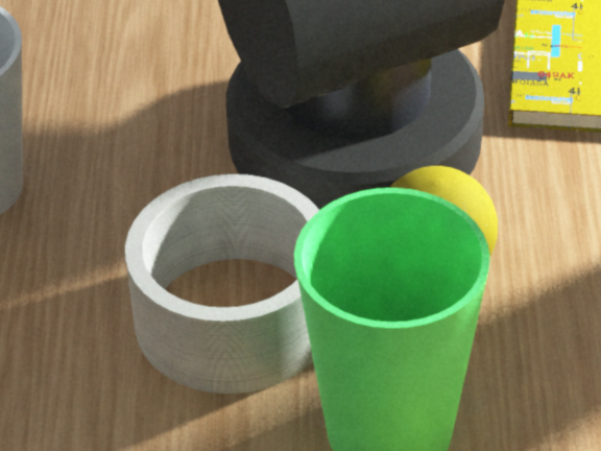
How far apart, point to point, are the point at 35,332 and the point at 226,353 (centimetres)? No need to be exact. approx. 10 centimetres
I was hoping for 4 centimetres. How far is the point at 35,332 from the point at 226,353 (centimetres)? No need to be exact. approx. 10 centimetres
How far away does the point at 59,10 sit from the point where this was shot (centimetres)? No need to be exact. approx. 102 centimetres
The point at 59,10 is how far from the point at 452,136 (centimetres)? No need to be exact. approx. 26 centimetres
